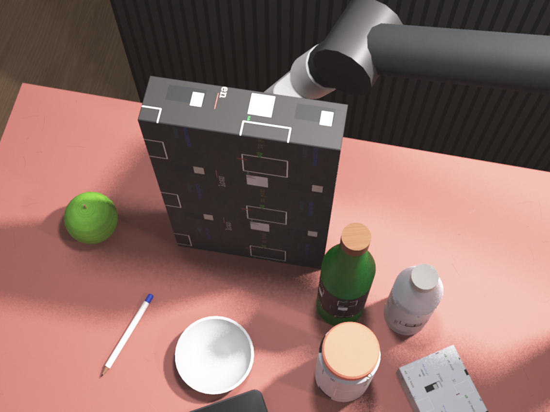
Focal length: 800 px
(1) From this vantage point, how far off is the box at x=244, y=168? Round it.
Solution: about 80 centimetres
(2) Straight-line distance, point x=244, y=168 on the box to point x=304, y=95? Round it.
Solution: about 14 centimetres
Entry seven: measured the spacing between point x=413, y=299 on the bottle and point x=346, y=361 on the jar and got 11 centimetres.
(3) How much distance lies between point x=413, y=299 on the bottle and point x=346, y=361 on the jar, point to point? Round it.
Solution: 11 centimetres
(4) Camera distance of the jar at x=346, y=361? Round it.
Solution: about 87 centimetres
